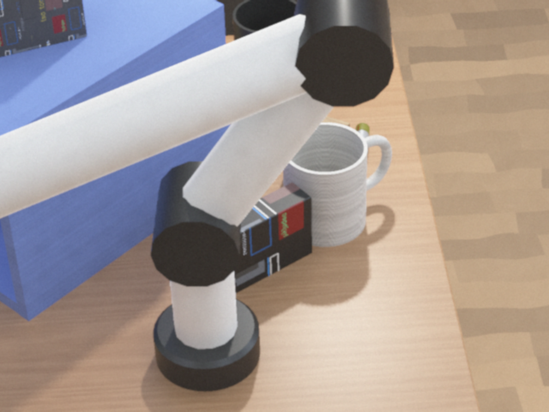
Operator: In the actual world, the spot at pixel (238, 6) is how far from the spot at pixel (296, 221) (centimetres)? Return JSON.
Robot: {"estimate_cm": 29}
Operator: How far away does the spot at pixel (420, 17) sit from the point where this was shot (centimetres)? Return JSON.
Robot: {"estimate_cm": 283}
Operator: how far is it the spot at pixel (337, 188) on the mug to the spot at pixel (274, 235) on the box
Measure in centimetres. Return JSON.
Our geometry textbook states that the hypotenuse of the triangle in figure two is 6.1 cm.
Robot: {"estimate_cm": 7}
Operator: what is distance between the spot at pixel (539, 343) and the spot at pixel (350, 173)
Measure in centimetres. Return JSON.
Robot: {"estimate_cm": 96}
